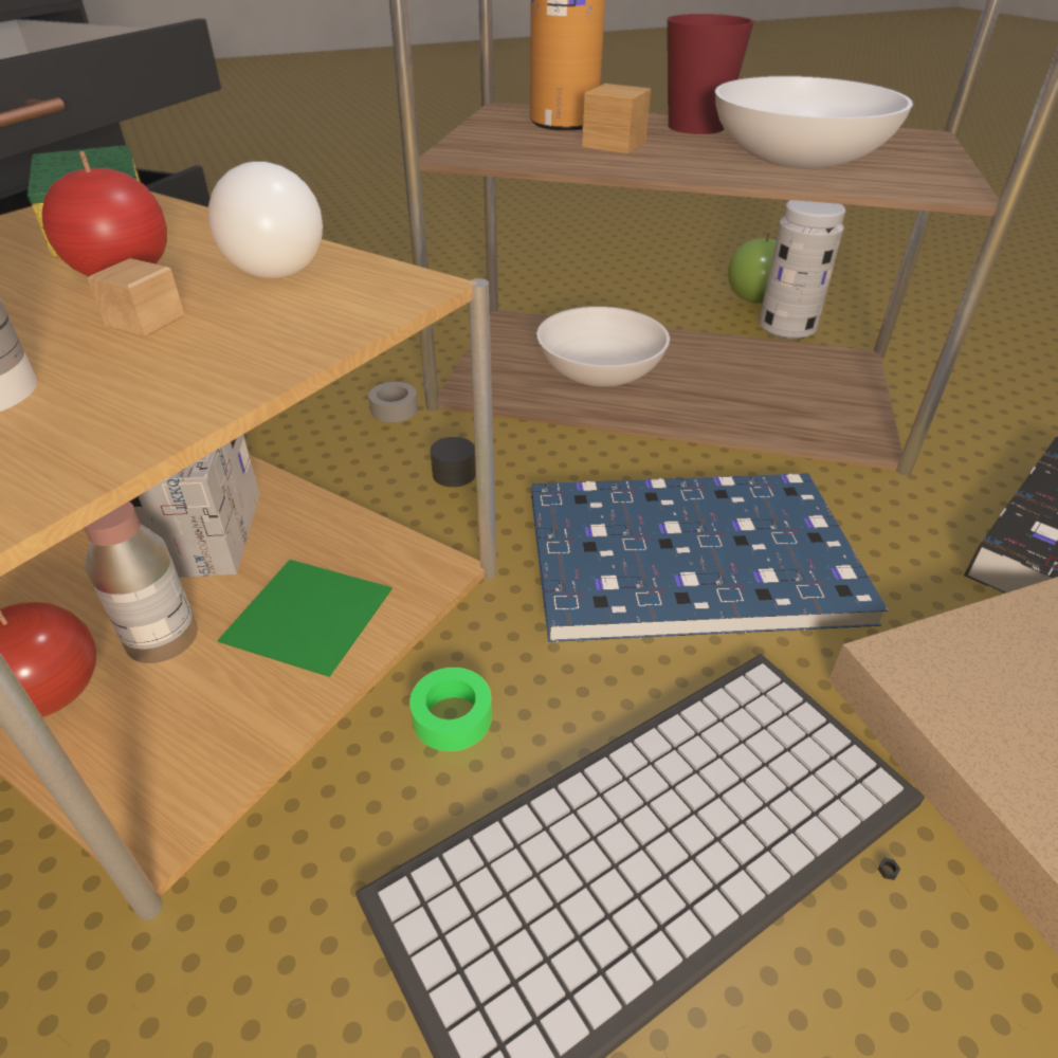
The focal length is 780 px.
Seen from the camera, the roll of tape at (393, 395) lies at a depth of 81 cm.
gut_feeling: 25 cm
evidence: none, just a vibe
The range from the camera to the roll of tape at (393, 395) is 81 cm.
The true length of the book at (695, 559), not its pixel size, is 25 cm.
